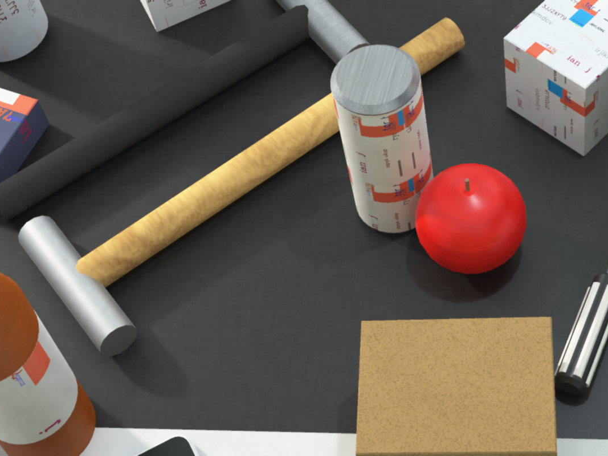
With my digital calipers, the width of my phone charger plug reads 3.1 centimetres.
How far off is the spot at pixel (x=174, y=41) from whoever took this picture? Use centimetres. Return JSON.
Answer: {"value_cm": 103.6}
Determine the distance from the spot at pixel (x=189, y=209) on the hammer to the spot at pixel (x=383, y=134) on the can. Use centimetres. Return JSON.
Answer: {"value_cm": 16.4}
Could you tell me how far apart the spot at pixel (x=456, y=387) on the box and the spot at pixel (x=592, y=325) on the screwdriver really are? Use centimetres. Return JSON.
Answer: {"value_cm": 11.1}
